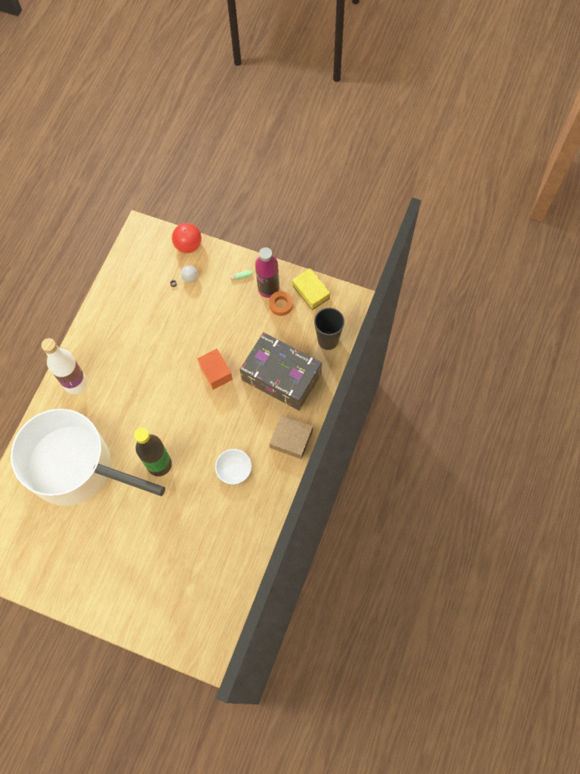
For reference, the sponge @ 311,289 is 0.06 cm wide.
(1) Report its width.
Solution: About 0.06 m, going by the photo. Is 0.06 cm a typo?
